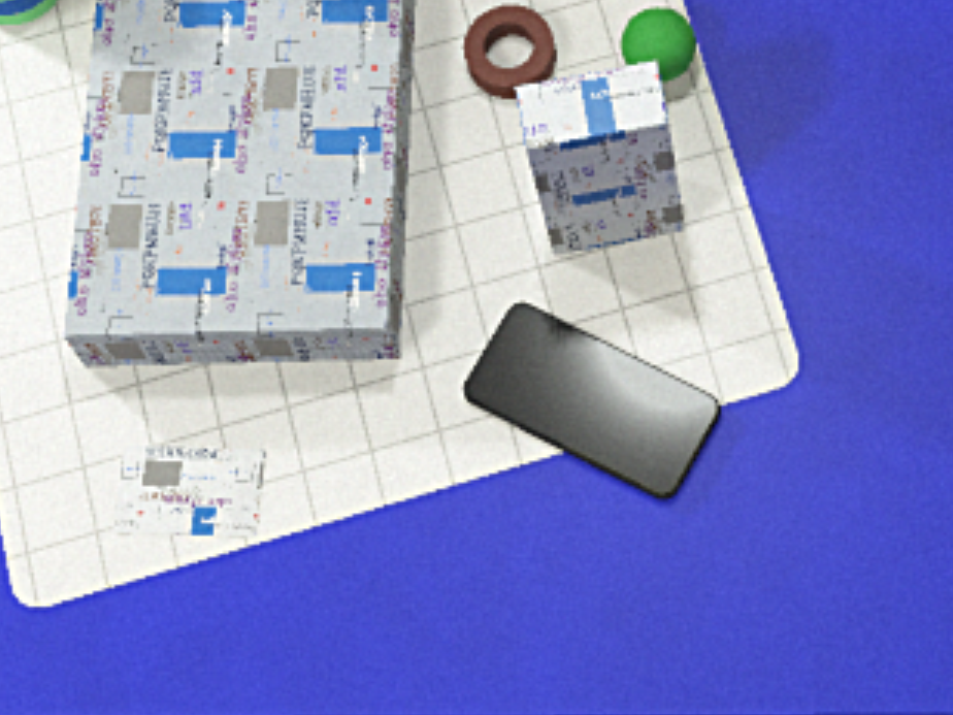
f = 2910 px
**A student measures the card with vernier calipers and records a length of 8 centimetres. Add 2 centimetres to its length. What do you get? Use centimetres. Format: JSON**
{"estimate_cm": 10}

